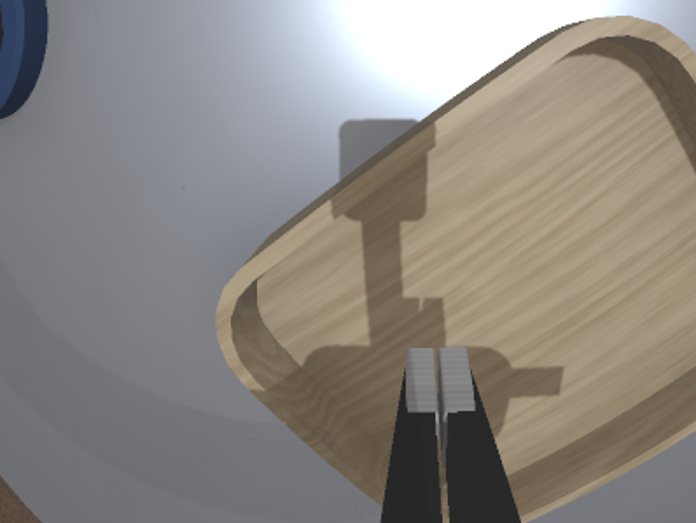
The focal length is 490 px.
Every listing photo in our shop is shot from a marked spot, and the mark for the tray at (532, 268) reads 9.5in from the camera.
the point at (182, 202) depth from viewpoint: 10.4in
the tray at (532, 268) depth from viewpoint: 9.5in
